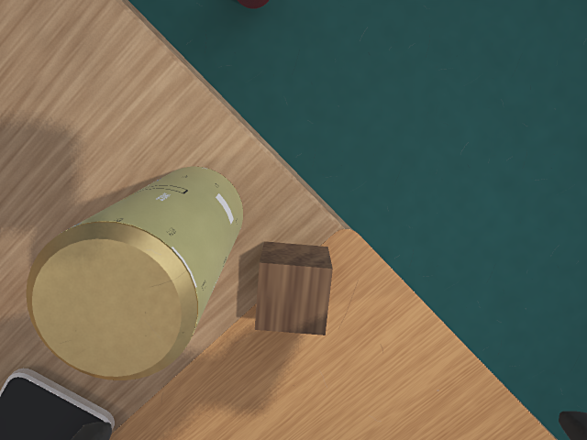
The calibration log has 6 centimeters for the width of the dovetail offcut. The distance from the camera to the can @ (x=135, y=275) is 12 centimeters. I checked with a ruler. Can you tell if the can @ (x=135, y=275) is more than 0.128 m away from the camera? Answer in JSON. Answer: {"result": false}
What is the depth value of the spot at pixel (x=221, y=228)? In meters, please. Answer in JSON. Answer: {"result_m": 0.173}
